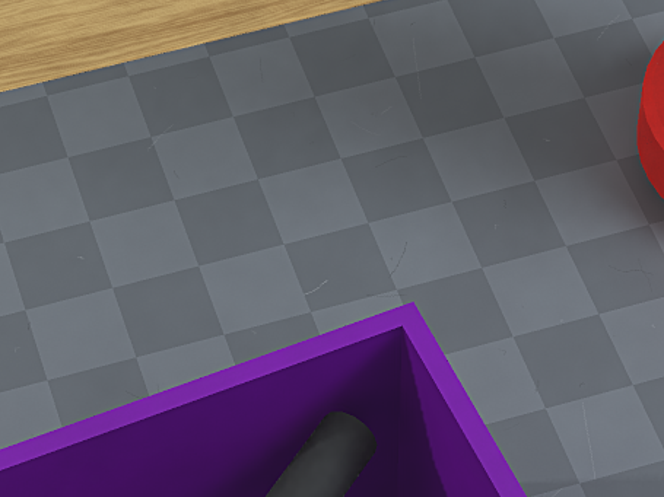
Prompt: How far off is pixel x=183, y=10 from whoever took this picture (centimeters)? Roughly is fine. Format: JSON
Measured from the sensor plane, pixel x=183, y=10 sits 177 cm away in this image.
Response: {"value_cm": 177}

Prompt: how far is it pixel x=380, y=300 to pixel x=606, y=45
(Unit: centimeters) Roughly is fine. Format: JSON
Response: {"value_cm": 14}

